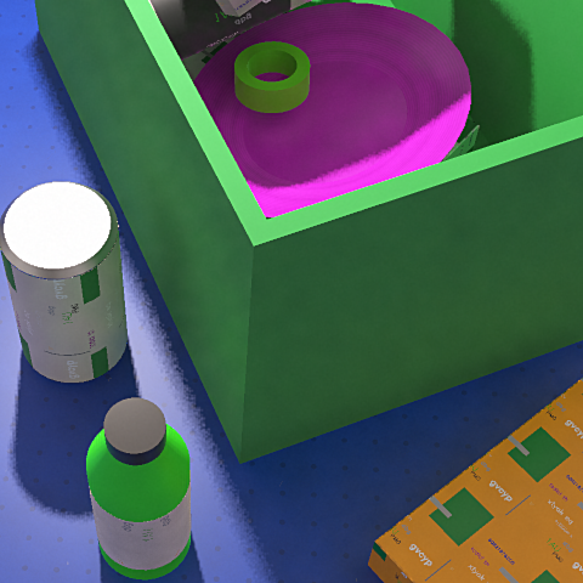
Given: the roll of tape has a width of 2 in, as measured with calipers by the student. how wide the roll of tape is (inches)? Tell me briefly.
2 in wide.
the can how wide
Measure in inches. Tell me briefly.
3 in wide.
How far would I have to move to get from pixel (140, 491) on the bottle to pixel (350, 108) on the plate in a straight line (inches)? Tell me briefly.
Straight line: 14 in.
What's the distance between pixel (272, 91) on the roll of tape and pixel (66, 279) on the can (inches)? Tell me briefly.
9 in
